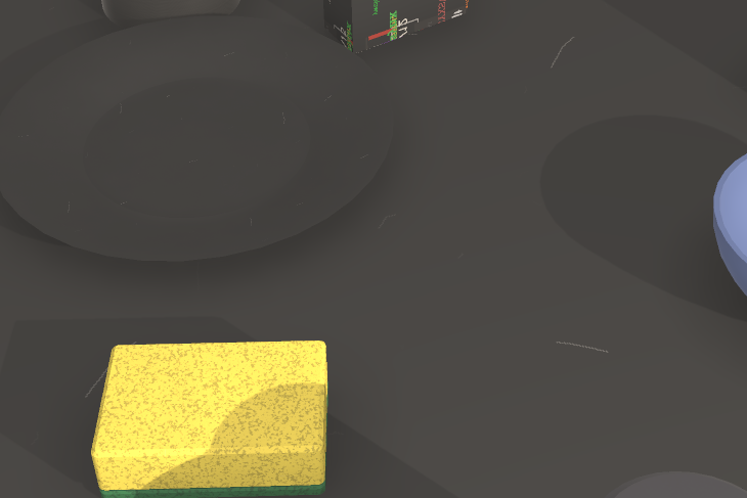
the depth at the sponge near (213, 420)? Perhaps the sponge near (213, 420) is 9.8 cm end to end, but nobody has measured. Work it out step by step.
Real size: about 9.9 cm
Endpoints: (98, 422), (327, 417)
Size in the image = sqrt((327 - 98)^2 + (422 - 417)^2) = 229 px
Focal length: about 1300 px
Depth = focal length * real size / size in the image = 1300 * 9.9 / 229 = 56.2 cm
